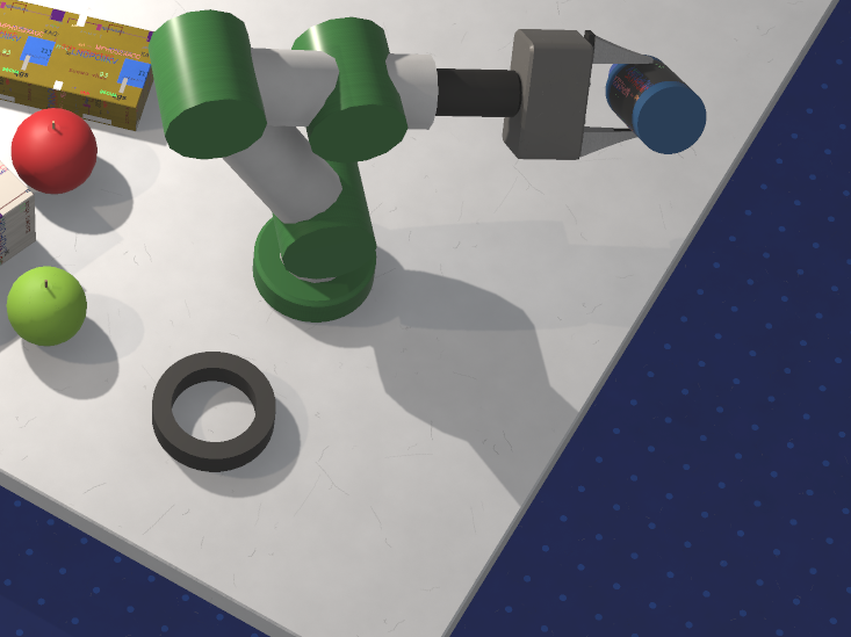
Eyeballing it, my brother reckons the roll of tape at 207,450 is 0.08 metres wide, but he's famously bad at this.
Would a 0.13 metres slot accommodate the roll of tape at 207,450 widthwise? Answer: Yes
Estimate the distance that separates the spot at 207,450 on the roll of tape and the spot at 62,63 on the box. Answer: Just about 0.43 metres.
